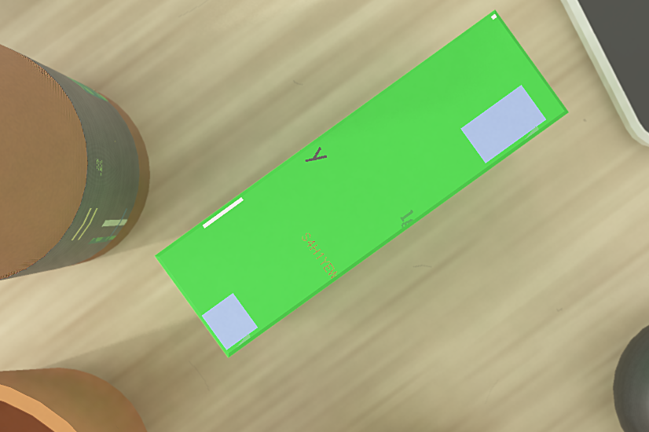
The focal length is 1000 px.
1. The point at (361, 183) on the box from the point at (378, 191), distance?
It comes to 4 mm.
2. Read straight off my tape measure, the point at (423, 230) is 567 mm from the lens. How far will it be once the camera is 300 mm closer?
That comes to 267 mm.
